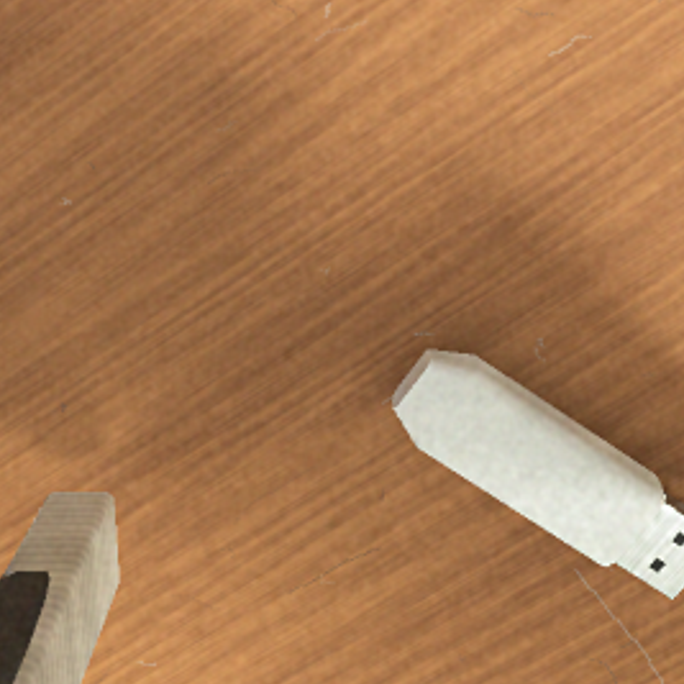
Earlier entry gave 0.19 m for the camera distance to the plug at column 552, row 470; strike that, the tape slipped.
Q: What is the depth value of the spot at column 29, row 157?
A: About 0.144 m
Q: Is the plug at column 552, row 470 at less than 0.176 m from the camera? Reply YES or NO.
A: YES
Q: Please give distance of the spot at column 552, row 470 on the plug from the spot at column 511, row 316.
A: About 0.022 m
